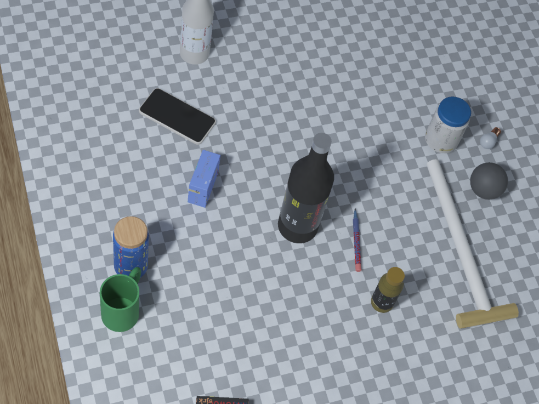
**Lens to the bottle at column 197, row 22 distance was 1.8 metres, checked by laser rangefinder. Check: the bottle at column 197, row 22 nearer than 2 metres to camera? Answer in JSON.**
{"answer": true}

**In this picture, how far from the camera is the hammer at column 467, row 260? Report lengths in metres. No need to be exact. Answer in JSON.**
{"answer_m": 1.7}

